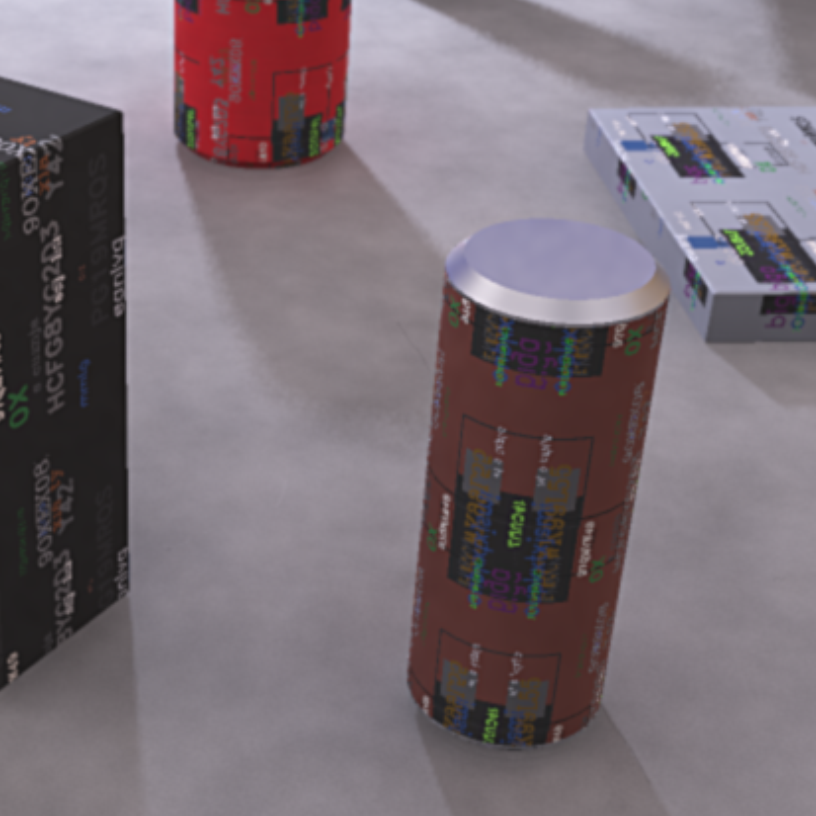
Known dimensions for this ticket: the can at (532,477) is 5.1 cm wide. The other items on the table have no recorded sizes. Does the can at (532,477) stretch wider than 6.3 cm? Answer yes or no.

No.

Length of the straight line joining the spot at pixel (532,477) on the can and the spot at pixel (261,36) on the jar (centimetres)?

39.9 cm.

